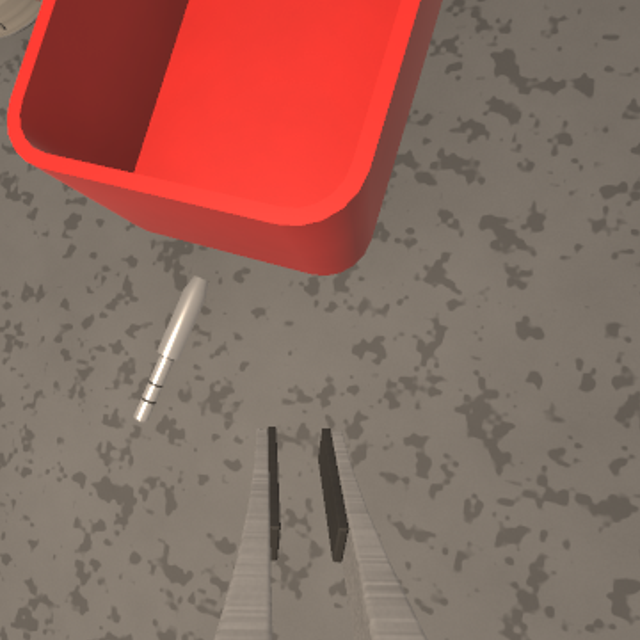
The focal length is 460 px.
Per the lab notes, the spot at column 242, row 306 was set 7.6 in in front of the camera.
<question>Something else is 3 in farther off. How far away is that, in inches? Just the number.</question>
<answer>10.6</answer>
